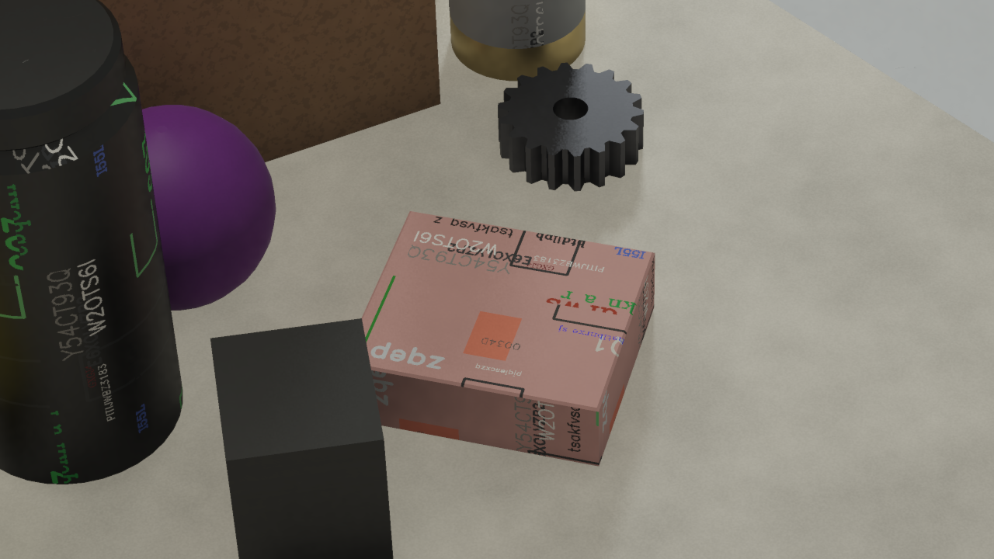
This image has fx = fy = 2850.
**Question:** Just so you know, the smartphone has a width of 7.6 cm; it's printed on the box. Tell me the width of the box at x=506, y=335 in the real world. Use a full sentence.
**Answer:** Edge to edge, the box at x=506, y=335 spans 8.8 cm.

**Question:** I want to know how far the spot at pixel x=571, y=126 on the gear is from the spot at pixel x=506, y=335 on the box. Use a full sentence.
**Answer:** The spot at pixel x=571, y=126 on the gear and the spot at pixel x=506, y=335 on the box are 11.6 cm apart.

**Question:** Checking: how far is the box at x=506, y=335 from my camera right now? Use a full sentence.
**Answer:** The z-distance from the camera to the box at x=506, y=335 is 90.2 cm.

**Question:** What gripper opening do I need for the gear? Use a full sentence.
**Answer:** The width across the gear works out to 5 cm.

